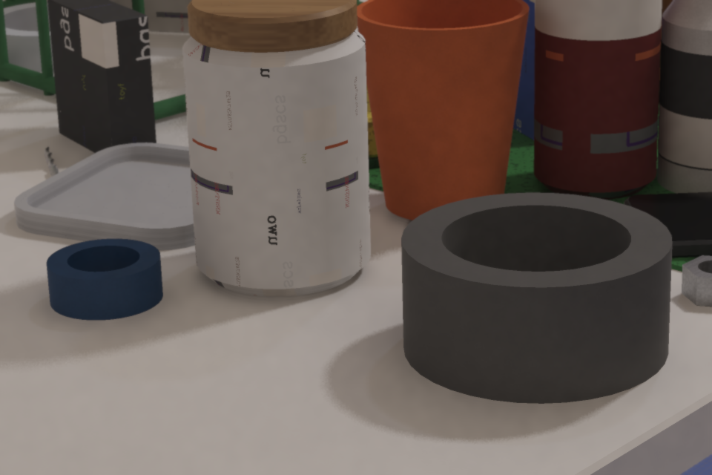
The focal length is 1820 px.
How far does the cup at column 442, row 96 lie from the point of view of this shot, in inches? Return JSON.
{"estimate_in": 33.5}
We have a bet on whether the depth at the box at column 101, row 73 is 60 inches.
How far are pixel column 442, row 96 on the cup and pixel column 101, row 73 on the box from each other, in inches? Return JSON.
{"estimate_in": 8.6}
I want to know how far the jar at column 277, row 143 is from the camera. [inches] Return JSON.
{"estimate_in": 30.5}
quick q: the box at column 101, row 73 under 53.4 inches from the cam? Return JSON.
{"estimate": true}
